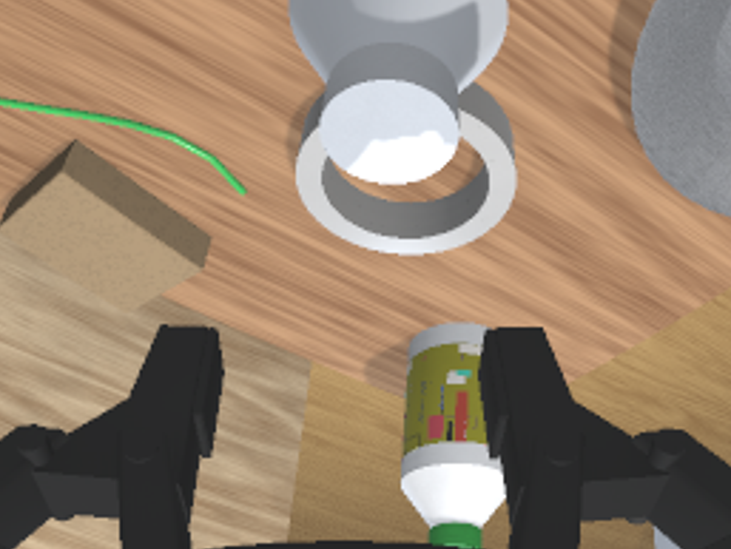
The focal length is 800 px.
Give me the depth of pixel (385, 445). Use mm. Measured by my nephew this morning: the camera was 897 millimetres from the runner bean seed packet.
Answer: 2031 millimetres
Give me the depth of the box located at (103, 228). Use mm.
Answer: 398 millimetres
